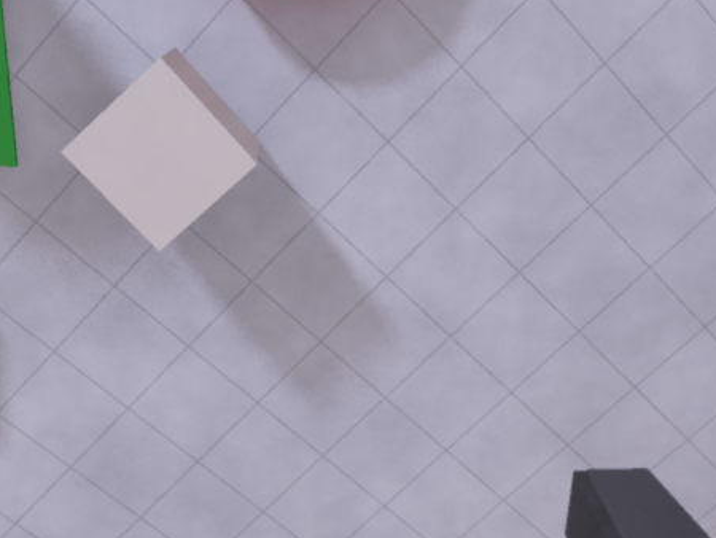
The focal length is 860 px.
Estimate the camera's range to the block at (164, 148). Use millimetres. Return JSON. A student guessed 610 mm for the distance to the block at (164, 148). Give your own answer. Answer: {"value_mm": 342}
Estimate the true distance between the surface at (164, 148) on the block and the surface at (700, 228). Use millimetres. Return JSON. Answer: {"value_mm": 264}
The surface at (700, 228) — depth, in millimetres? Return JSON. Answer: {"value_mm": 433}
